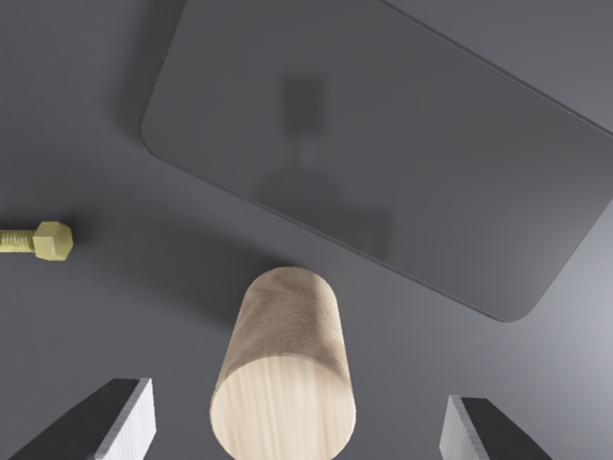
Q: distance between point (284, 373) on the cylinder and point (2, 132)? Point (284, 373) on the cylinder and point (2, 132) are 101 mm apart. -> 101 mm
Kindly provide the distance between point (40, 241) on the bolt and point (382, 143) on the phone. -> 95 mm
